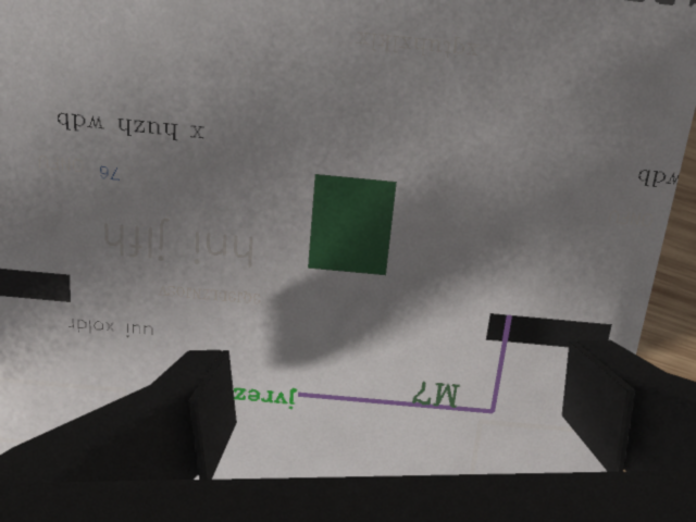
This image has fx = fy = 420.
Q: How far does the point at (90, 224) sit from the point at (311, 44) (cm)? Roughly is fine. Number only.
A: 8
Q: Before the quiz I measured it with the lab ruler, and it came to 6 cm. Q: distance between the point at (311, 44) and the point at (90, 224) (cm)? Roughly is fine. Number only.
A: 6
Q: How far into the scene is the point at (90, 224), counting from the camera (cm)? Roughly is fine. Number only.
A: 9
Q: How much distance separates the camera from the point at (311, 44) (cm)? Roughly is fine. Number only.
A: 8
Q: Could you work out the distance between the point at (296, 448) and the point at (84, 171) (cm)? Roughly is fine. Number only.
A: 8
